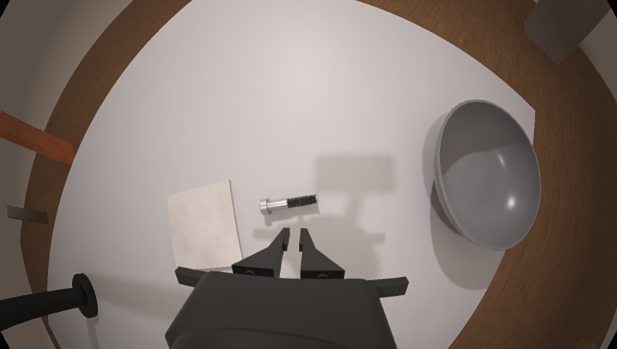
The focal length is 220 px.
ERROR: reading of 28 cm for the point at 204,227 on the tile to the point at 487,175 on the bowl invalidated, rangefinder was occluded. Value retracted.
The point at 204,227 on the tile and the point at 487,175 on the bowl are 32.6 cm apart.
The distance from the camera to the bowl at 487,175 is 19 cm.
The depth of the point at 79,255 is 22.8 cm.
